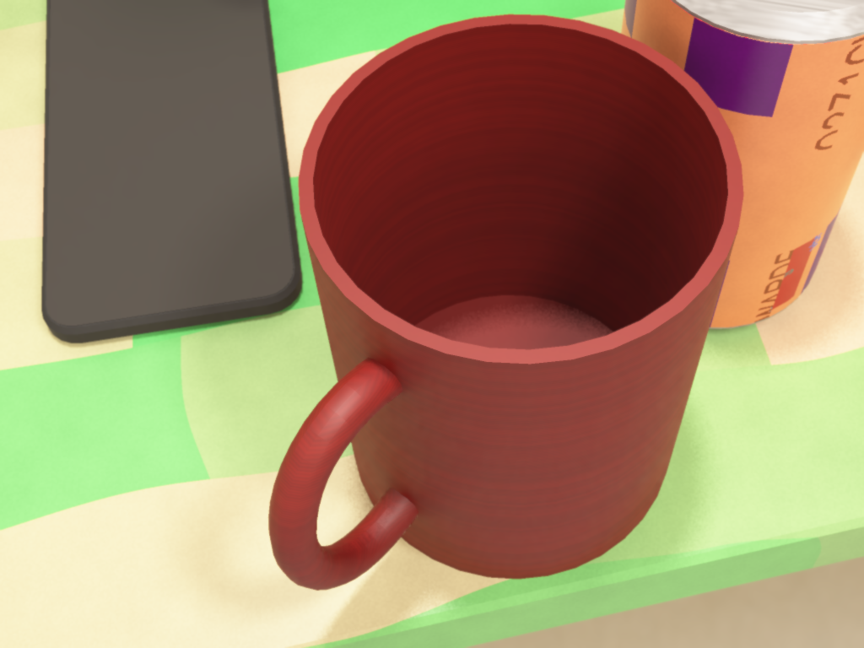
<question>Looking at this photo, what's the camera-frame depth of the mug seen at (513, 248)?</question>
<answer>0.335 metres.</answer>
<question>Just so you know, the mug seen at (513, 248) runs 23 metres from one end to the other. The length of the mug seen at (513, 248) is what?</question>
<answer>It looks closer to 0.141 metres, so I'd double-check that 23 metres.</answer>
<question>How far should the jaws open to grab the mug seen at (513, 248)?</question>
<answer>0.08 metres.</answer>
